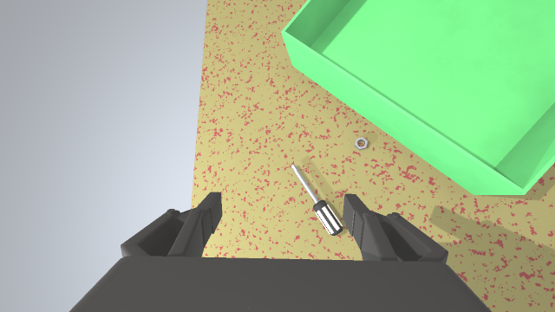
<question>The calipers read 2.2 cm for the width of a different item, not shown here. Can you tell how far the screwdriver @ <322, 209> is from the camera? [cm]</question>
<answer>32.7 cm</answer>
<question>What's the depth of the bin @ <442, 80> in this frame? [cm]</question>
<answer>33.1 cm</answer>
